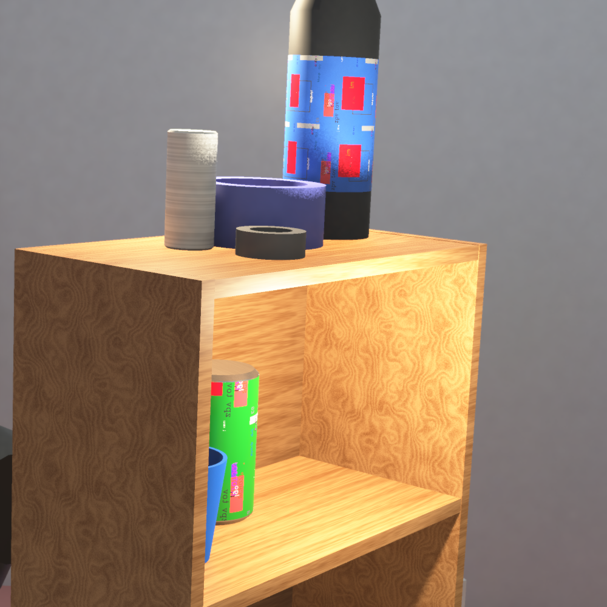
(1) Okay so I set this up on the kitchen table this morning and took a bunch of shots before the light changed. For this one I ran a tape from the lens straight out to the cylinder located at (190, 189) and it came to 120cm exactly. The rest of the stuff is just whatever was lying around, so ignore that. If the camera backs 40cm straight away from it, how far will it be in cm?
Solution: 160cm
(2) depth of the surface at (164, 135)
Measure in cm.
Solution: 502.4cm
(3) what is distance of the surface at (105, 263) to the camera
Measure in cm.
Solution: 109.4cm
